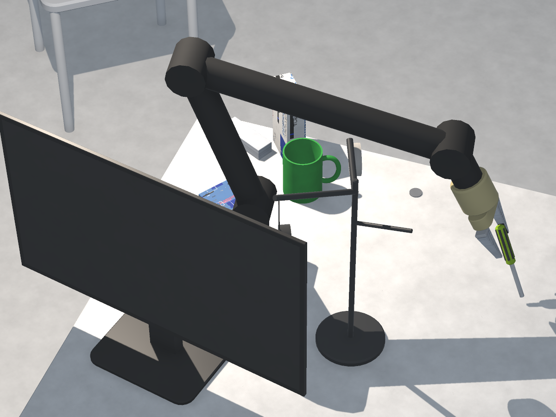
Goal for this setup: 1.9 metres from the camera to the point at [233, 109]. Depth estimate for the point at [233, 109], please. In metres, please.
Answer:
4.96 m
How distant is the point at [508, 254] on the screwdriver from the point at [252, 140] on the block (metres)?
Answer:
0.62 m
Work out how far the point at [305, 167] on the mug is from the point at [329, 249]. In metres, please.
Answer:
0.17 m
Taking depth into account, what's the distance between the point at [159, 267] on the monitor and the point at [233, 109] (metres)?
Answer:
2.05 m
